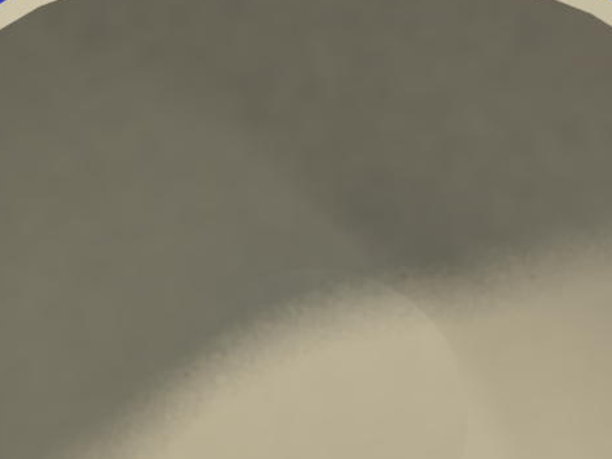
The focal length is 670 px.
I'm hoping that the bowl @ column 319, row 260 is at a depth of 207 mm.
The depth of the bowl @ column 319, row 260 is 161 mm.
